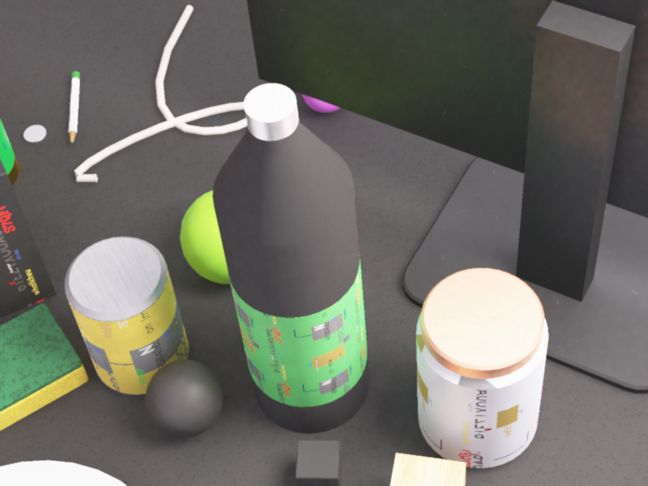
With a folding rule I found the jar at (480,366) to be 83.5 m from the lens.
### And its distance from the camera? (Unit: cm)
83.5 m can't be right. It looks like about 83.5cm.

